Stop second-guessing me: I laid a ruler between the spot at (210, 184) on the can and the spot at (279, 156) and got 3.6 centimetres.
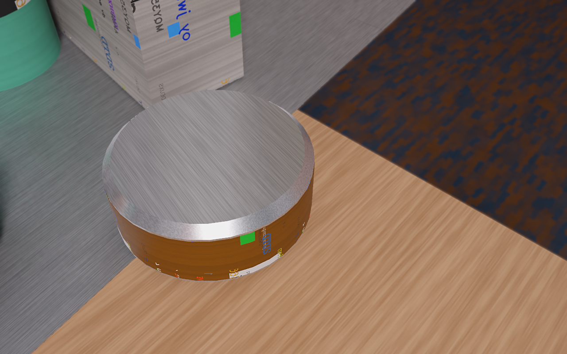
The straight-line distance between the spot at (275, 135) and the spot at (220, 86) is 10.9 centimetres.
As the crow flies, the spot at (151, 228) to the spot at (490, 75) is 212.9 centimetres.
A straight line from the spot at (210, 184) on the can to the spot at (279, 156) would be 3.6 centimetres long.
